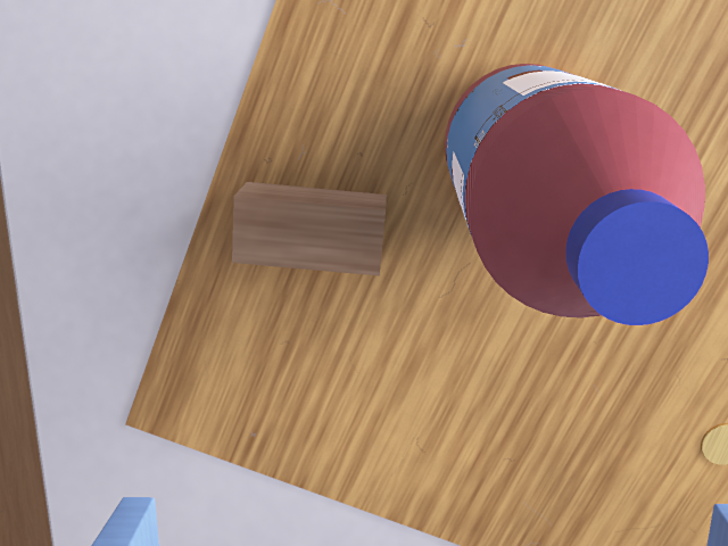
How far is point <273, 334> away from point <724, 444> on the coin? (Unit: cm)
23.7 cm

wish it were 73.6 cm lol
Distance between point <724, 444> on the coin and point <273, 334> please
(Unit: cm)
23.7 cm

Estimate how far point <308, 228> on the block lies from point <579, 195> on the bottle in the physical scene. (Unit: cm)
15.6 cm

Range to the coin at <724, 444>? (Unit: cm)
37.9 cm

